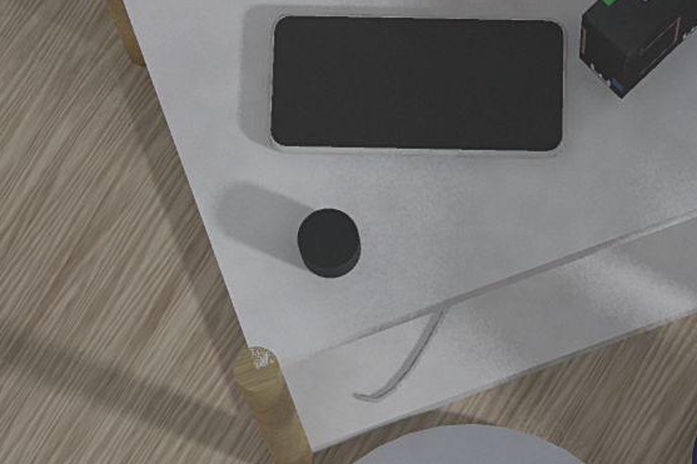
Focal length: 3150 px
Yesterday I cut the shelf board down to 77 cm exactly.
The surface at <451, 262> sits 147 cm from the camera.
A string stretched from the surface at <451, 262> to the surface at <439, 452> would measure 25 cm.
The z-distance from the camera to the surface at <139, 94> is 178 cm.
